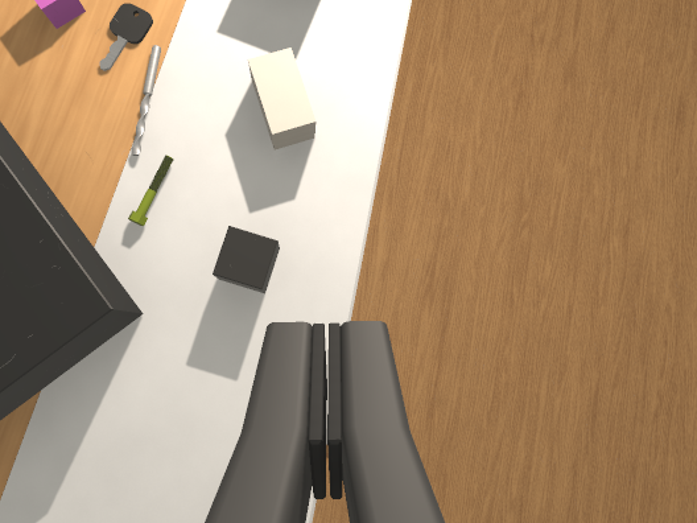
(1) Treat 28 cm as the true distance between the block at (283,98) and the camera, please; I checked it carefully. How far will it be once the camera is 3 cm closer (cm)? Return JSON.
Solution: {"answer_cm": 25}
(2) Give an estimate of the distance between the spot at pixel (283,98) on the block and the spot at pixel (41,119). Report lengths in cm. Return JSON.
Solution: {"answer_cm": 13.1}
